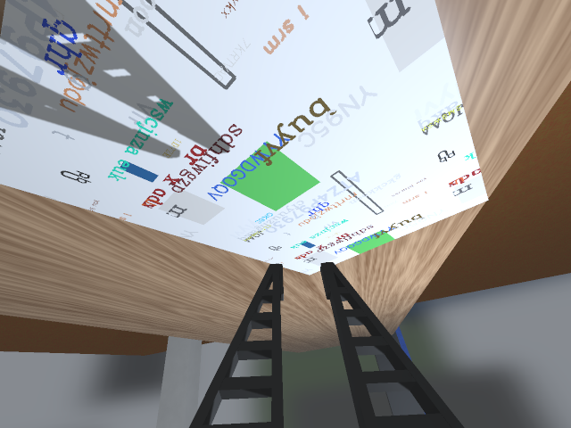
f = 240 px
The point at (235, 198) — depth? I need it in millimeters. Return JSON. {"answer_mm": 169}
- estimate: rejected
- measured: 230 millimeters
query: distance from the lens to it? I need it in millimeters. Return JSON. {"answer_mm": 230}
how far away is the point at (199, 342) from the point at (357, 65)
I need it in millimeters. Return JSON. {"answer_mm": 2234}
